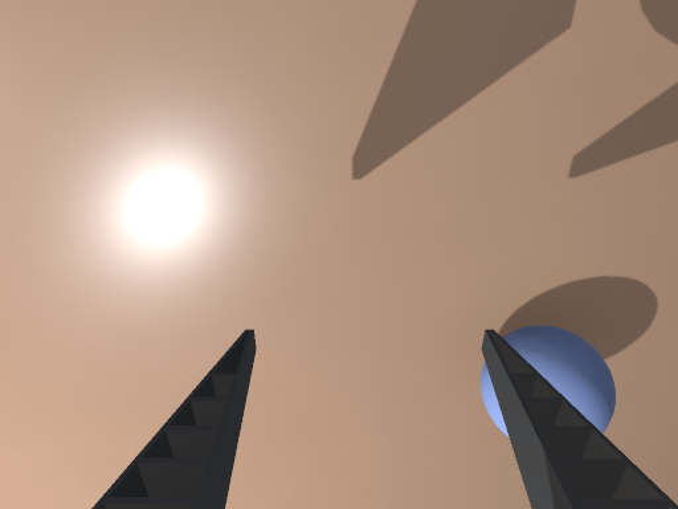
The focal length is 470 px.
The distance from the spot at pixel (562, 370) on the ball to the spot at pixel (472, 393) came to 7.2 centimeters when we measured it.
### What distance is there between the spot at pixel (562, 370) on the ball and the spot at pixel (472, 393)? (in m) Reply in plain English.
According to the information above, 0.072 m.

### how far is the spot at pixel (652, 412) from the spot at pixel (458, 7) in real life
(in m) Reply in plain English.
0.236 m

